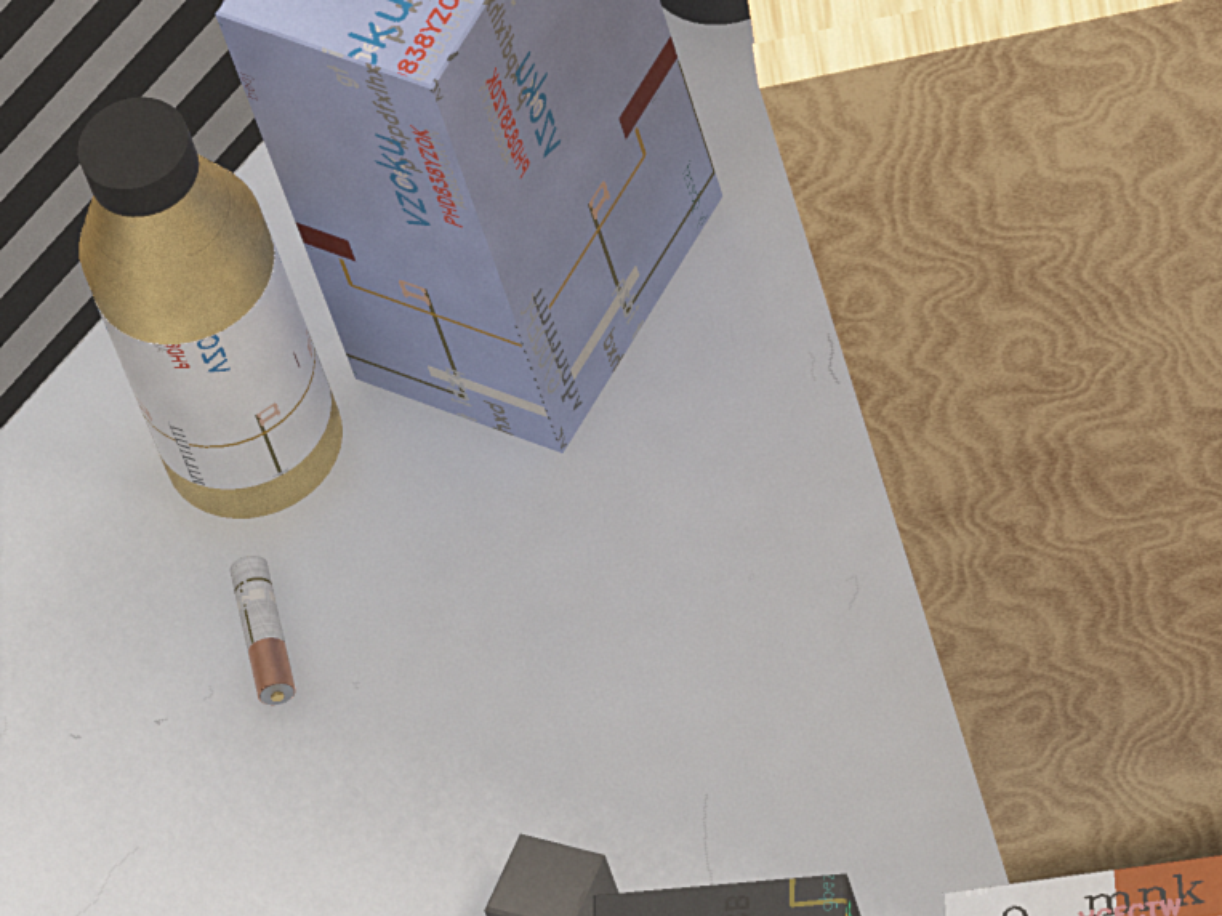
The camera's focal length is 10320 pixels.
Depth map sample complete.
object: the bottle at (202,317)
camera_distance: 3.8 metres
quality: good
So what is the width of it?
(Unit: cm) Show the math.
Distance from the camera = 380.0 cm (as stated)
Endpoints: (113, 341), (283, 271)
Apparent size = √((283 - 113)² + (341 - 271)²) = 184 px
Actual size = distance from the camera × apparent size / focal length = 380.0 × 184 / 10320 = 6.8 cm
